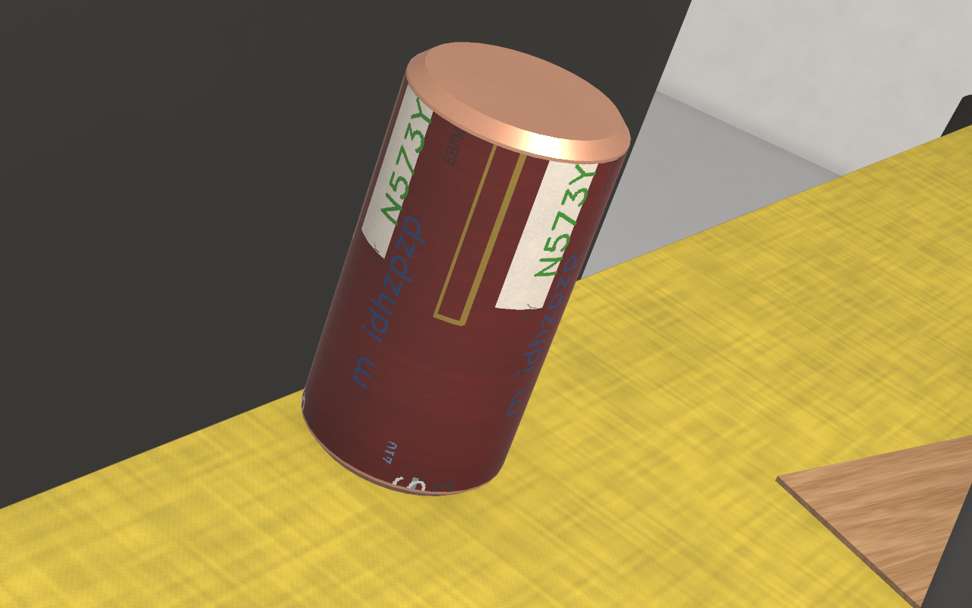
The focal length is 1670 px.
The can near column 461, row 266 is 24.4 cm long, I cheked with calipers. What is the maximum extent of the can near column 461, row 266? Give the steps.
True size = 24.4 cm (given)
So the length is 24.4 cm.
